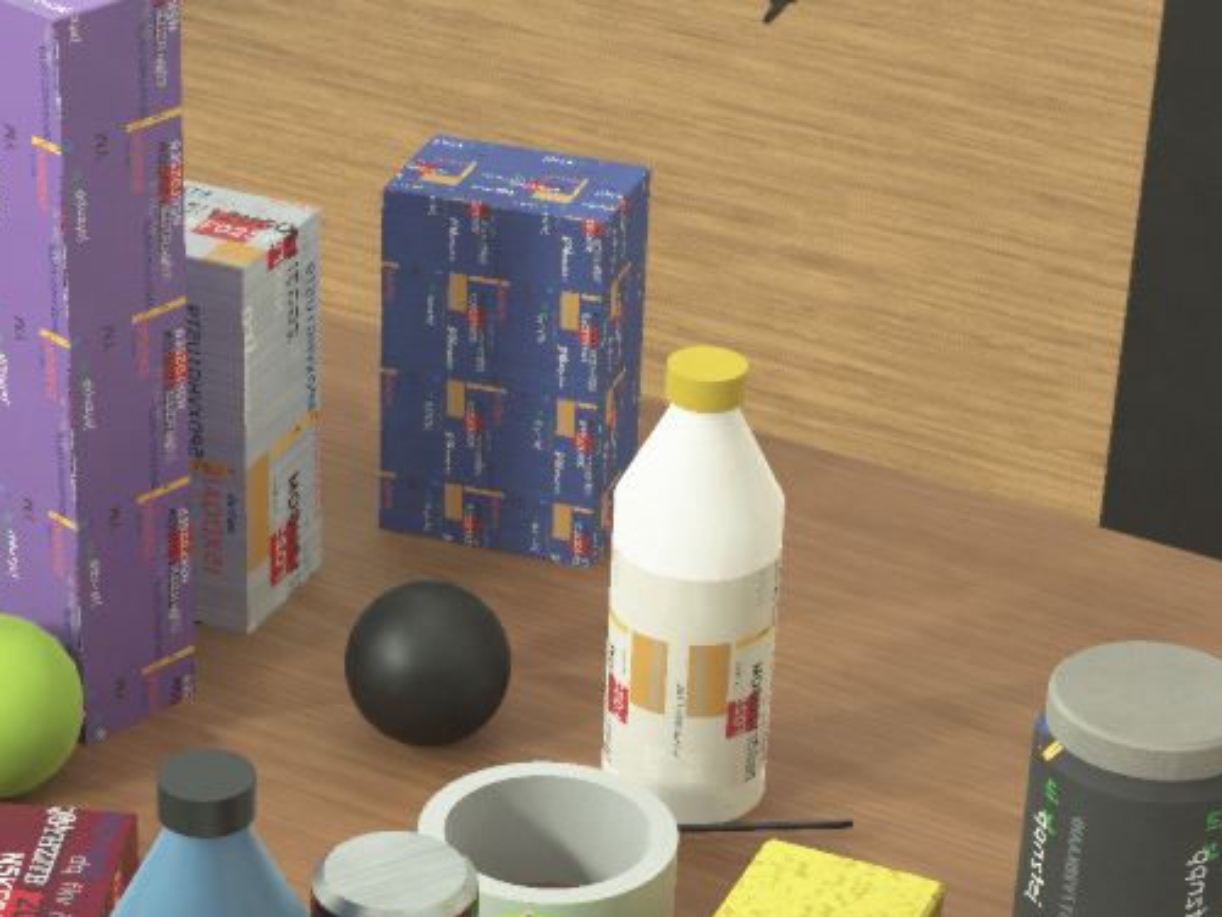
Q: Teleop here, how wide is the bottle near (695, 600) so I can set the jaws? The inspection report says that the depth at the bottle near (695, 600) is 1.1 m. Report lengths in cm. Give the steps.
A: Distance from the camera = 110.0 cm (your figure)
Edge pixels: (613, 581), (779, 589)
Size in the image = sqrt((779 - 613)**2 + (589 - 581)**2) = 166 px
Focal length ~ 3650 px
Real size = distance from the camera * size in the image / focal length = 110.0 * 166 / 3650 = 5.0 cm
